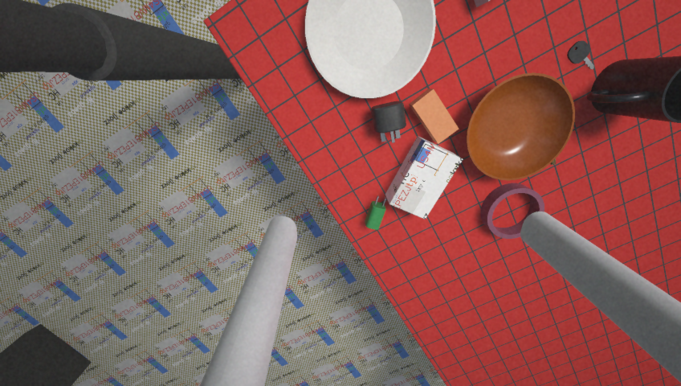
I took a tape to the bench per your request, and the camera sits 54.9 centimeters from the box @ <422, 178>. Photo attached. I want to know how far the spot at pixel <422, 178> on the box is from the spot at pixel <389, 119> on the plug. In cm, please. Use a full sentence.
The segment joining the spot at pixel <422, 178> on the box and the spot at pixel <389, 119> on the plug has a length of 13.3 centimeters.
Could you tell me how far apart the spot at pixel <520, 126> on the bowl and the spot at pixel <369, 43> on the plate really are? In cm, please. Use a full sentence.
From the spot at pixel <520, 126> on the bowl to the spot at pixel <369, 43> on the plate it is 33.9 centimeters.
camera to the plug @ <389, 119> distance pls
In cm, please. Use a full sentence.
The depth of the plug @ <389, 119> is 50.3 centimeters.
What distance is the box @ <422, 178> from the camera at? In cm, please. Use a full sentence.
Seen from the camera, the box @ <422, 178> lies at a depth of 54.9 centimeters.
